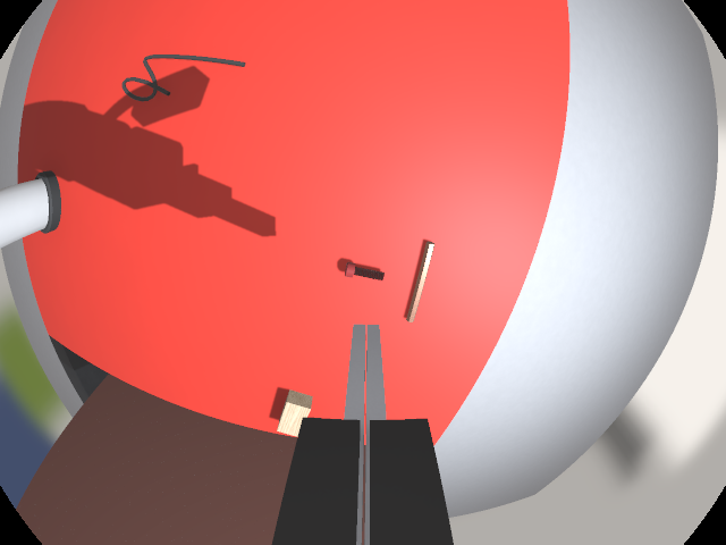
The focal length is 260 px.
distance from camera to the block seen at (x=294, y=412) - 26.6 centimetres
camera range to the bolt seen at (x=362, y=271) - 21.7 centimetres
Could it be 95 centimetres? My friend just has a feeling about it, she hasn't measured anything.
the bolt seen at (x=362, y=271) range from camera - 21.7 centimetres
